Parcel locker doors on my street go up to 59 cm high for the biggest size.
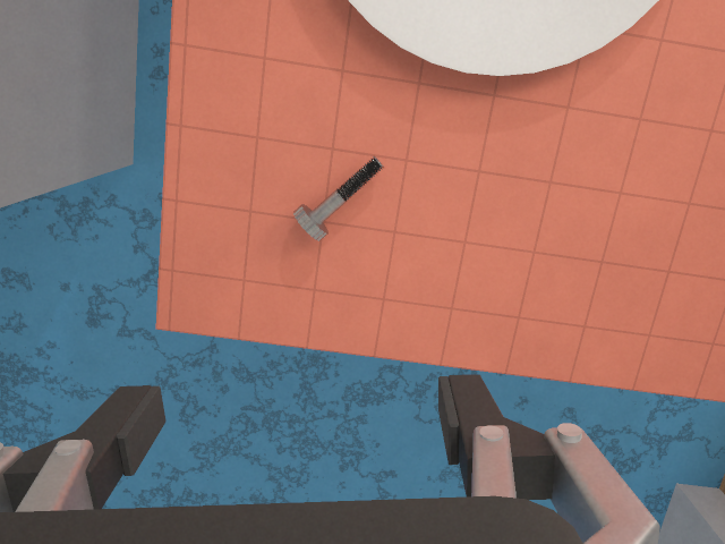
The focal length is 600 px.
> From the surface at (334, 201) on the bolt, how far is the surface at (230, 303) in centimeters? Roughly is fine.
roughly 12 cm
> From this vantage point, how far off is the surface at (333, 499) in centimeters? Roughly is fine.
roughly 147 cm
